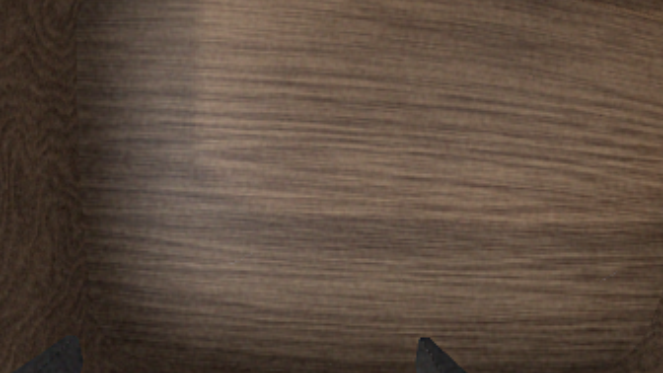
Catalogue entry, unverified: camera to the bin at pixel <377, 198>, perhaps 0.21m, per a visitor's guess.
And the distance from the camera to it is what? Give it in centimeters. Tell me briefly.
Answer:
In camera coordinates, the bin at pixel <377, 198> has a depth of 18.5 centimetres.
